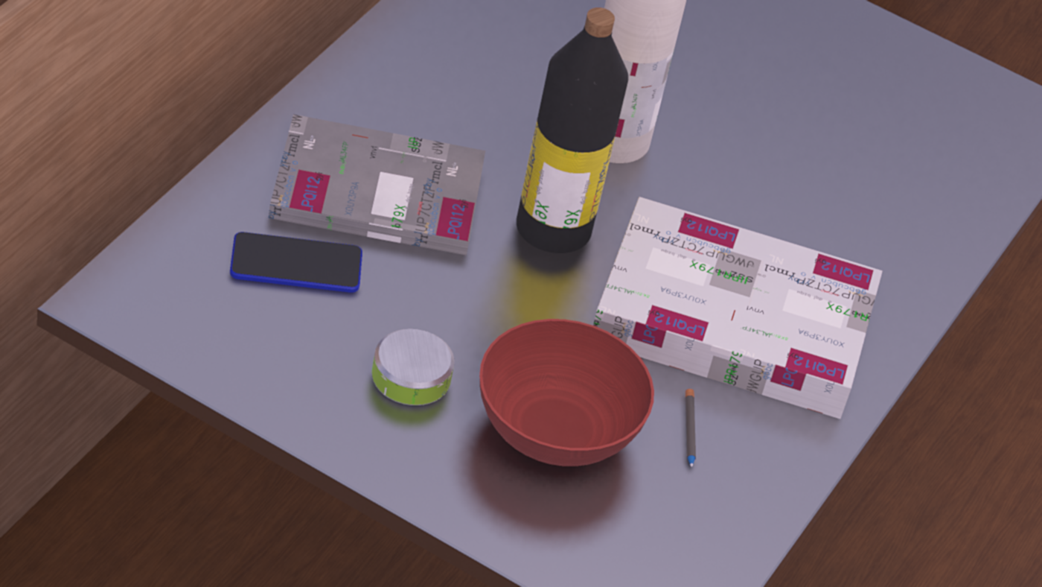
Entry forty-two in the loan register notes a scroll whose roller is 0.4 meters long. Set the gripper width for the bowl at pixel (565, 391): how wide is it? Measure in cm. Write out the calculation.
Distance ≈ 287.7 cm
Opposite edges: (481, 392), (653, 392)
Span in the image = 653 - 481 = 172 px
Focal length ≈ 2750 px
Physical span = distance * span in the image / focal length = 287.7 * 172 / 2750 = 18.0 cm
